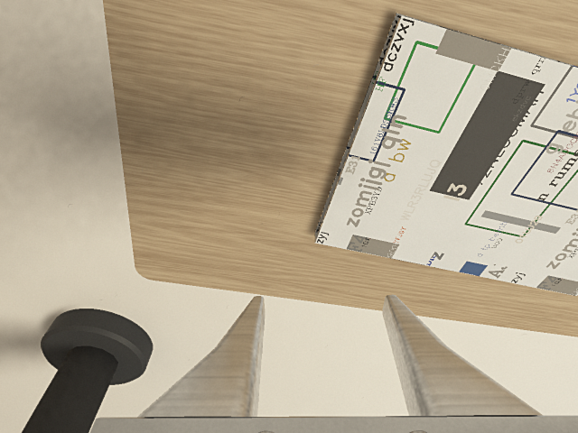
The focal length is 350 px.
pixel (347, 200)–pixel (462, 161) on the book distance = 2.7 in
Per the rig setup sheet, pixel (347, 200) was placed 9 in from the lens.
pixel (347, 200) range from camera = 9 in
